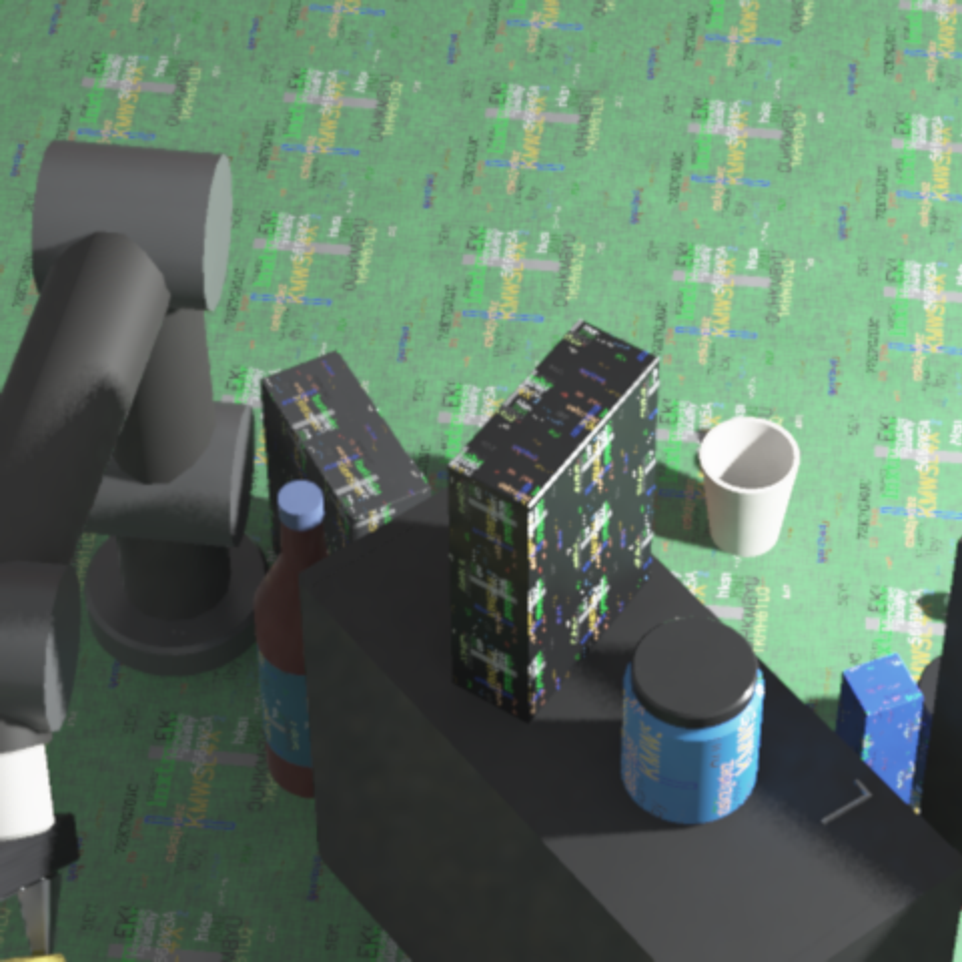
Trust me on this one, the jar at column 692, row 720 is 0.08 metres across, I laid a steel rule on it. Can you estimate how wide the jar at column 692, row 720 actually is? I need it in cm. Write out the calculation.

Actual span: about 8.0 cm (as stated)
There's nothing to calculate: the width is 8.0 cm.
